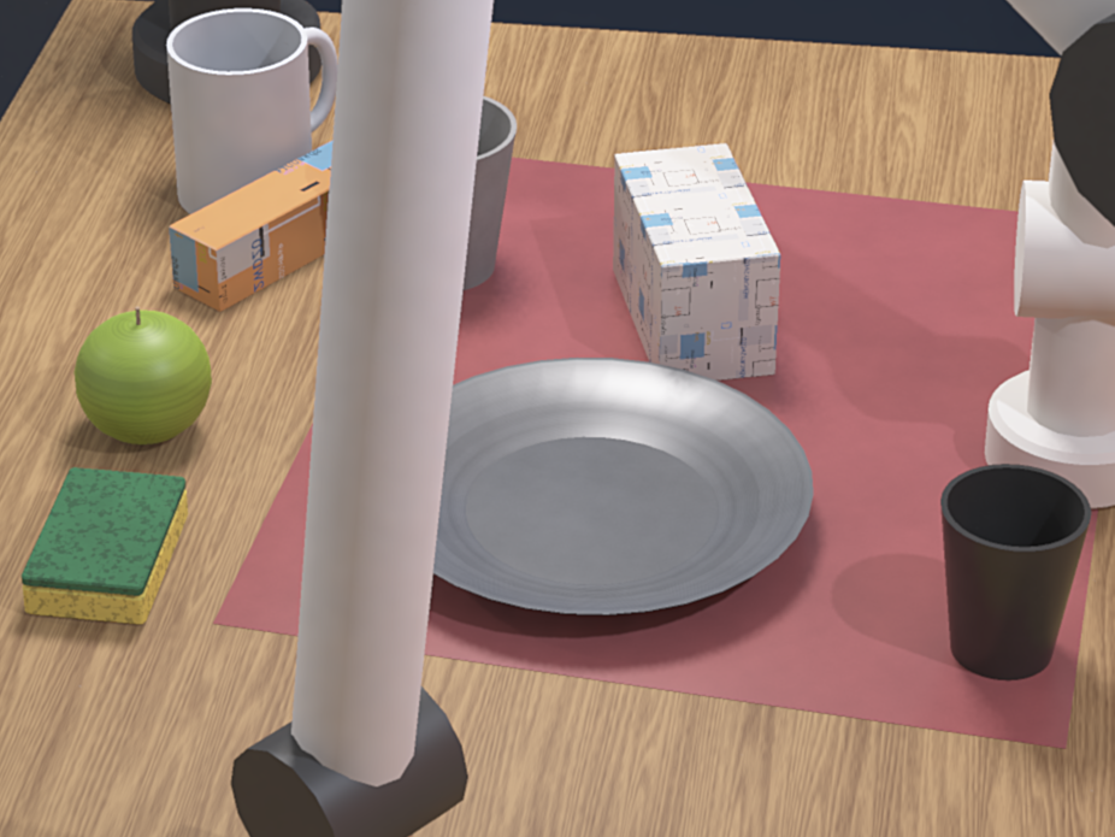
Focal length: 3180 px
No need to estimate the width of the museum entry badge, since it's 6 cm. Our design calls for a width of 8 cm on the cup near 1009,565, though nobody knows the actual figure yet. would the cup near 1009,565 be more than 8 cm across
No
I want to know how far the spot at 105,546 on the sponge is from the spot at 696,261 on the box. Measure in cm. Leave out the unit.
36
